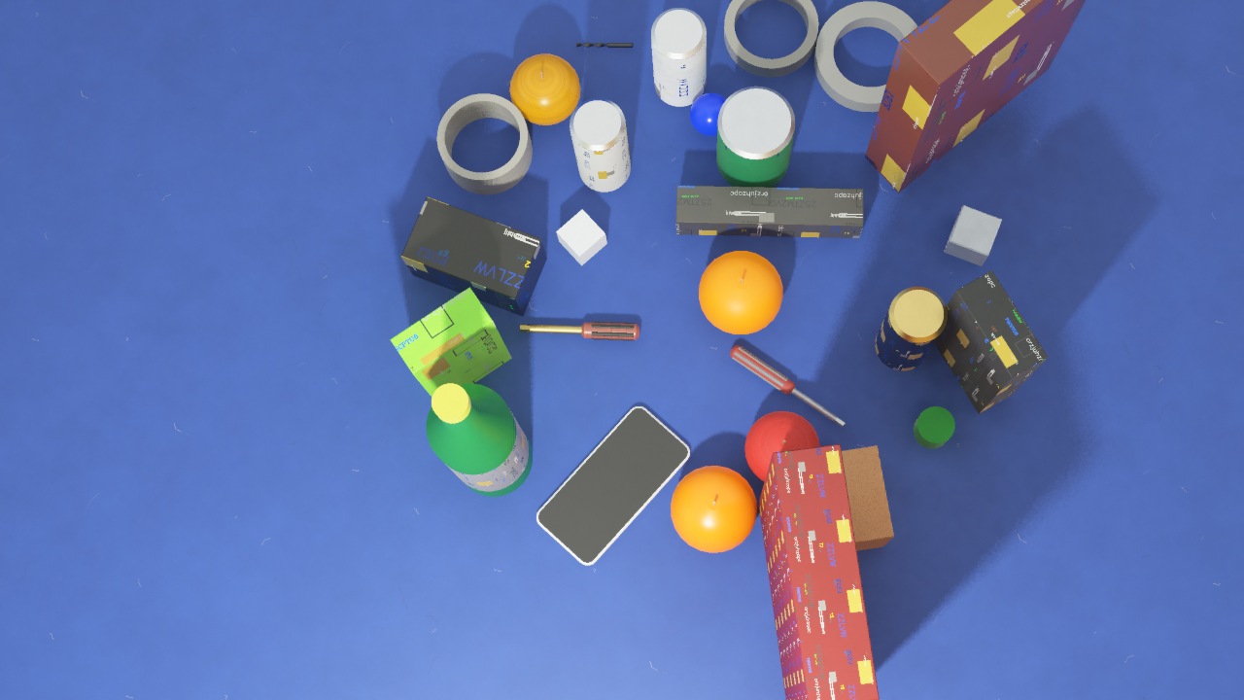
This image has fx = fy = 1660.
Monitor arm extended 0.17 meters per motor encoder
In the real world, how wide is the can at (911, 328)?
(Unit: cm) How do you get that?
Distance from the camera ≈ 151.4 cm
Edges: (885, 316), (935, 341)
Size in the image = √((935 − 885)² + (341 − 316)²) = 56 px
Real size = distance from the camera × size in the image ÷ focal length = 151.4 × 56 ÷ 1660 = 5.1 cm
